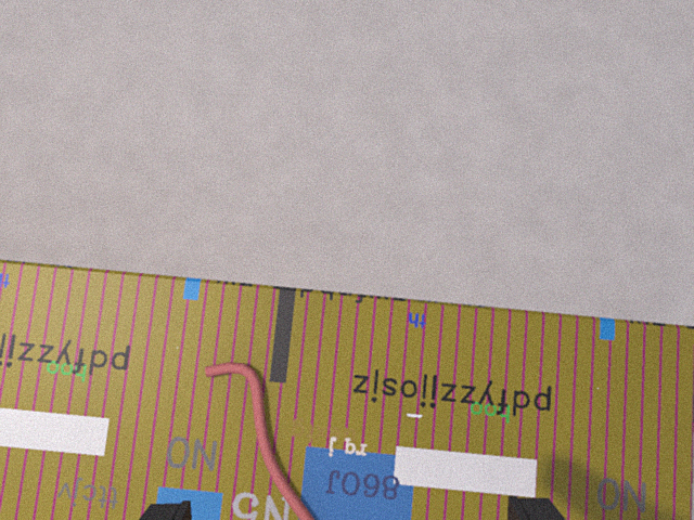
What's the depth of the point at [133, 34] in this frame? around 1021 mm
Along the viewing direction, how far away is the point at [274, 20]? around 1027 mm
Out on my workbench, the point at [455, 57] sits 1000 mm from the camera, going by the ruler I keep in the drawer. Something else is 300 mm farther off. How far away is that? 1300 mm
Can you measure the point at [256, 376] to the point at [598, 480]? around 185 mm
